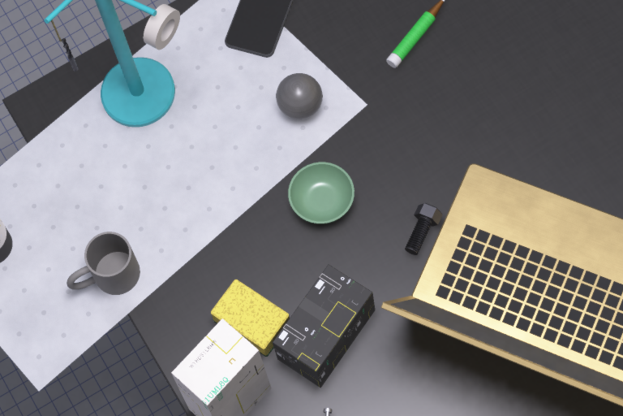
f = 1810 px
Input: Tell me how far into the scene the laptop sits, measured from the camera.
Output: 2.43 m
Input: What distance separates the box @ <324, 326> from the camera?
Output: 2.38 m
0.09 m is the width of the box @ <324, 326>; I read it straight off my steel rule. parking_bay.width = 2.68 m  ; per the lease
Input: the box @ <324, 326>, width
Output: 0.09 m
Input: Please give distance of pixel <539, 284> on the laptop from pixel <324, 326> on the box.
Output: 0.31 m
